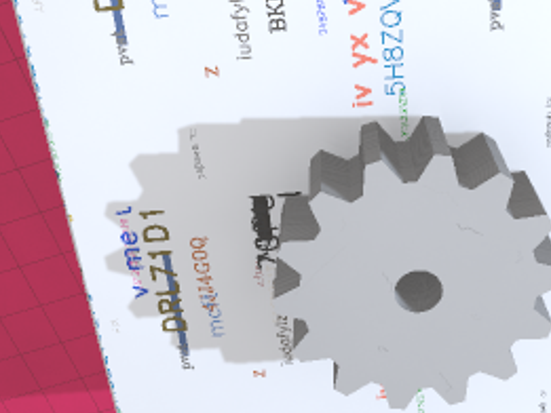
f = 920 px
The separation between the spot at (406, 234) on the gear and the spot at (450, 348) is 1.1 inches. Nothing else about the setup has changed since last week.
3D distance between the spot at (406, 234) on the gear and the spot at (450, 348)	1.1 inches
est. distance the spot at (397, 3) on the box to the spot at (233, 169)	1.9 inches
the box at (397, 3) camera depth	7.1 inches
